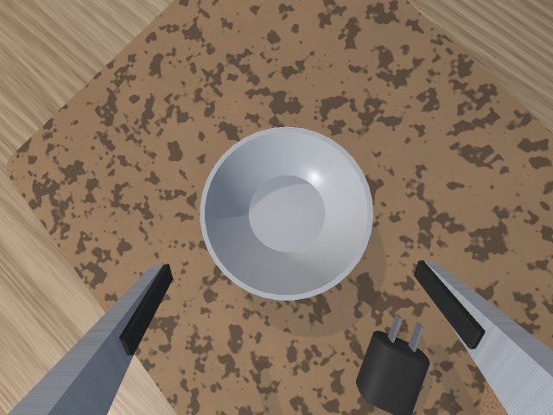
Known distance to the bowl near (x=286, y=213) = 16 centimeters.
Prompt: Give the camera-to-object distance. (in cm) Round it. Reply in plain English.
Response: I'll go with the given 16 centimeters.

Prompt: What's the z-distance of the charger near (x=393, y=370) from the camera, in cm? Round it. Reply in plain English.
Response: 13 centimeters.

